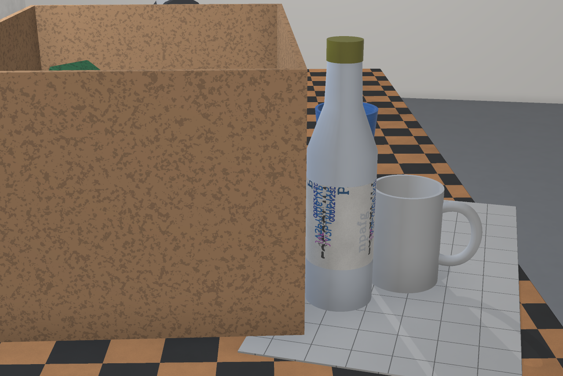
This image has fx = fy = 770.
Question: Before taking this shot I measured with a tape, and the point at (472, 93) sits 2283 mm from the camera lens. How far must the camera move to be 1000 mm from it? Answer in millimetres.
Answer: That would be 1283 mm.

